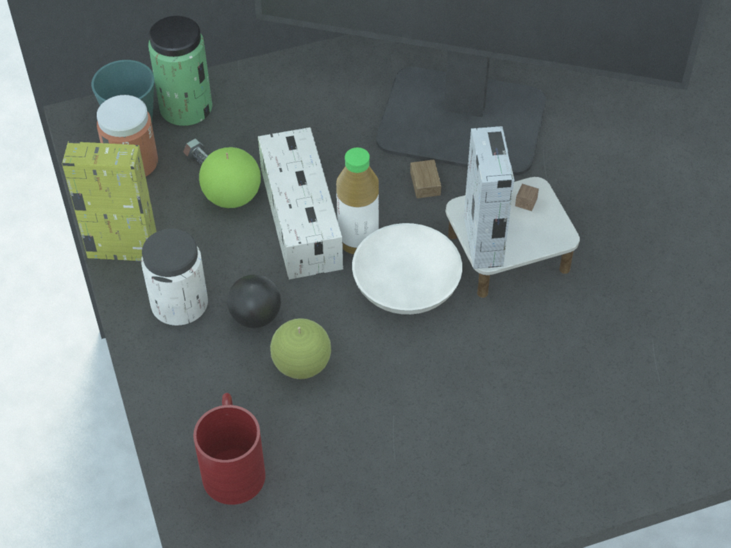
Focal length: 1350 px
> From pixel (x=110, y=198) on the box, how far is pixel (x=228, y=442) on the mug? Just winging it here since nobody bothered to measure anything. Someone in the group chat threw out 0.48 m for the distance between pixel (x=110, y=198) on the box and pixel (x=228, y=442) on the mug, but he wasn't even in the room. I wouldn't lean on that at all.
around 0.34 m
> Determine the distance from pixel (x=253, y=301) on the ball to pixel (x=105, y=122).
around 0.33 m
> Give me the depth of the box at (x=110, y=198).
around 1.66 m
